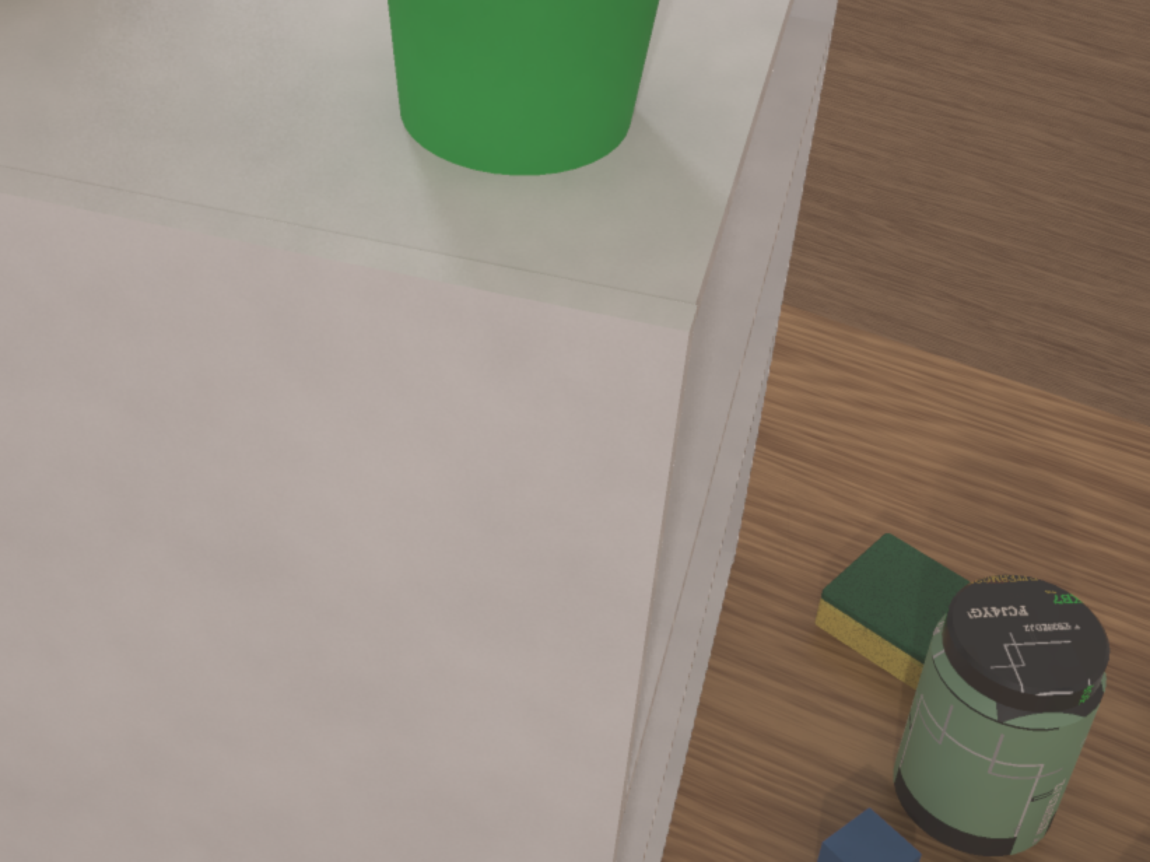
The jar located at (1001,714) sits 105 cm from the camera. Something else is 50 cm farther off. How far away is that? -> 155 cm
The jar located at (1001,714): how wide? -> 10 cm
